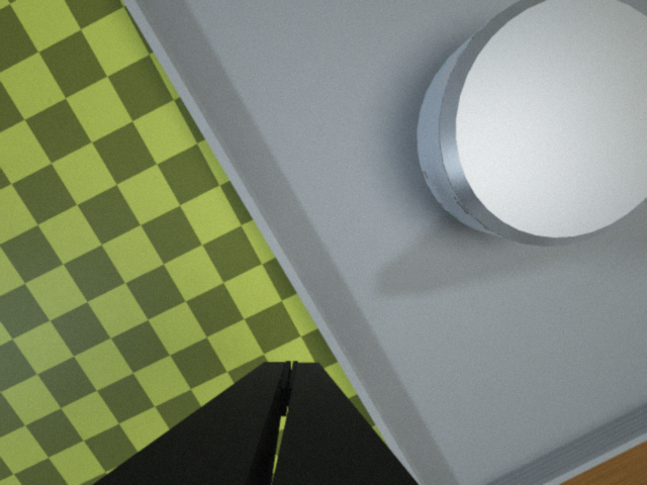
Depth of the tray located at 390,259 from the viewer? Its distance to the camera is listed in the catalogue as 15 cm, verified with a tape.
15 cm
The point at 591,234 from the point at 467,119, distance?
5.7 cm
